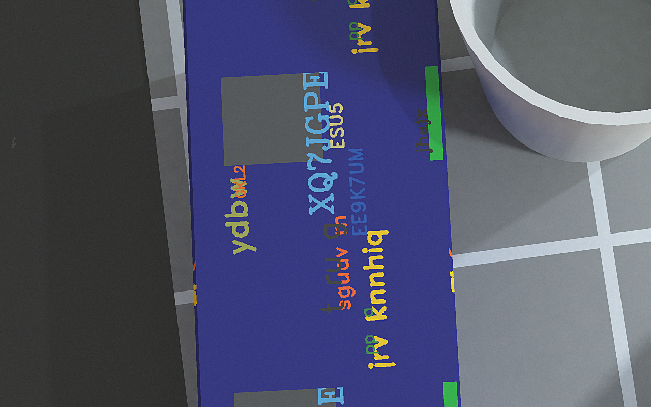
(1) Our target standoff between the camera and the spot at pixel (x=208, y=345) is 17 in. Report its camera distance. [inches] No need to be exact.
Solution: 23
